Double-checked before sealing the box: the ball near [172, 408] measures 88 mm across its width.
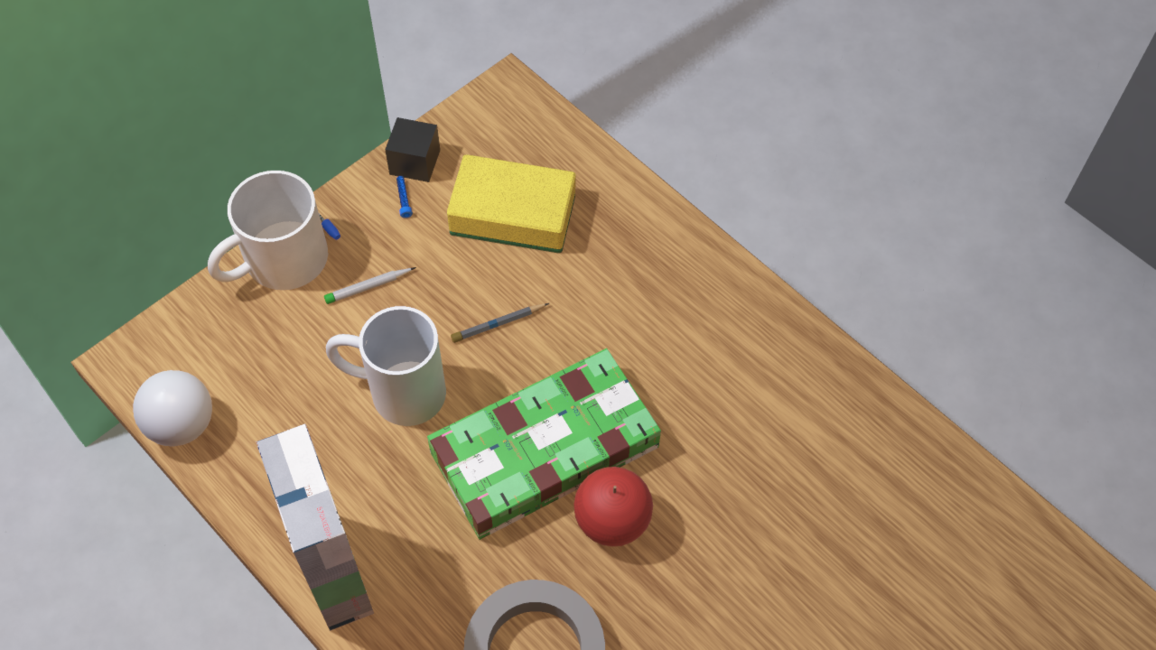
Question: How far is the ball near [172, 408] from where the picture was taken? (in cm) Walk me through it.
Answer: Real span = 8.8 cm (your figure)
Edges: (134, 408), (211, 408)
Span in the image = 211 - 134 = 77 px
Focal length ~ 1390 px
Distance from the camera = focal length * real span / span in the image = 1390 * 8.8 / 77 = 158.9 cm
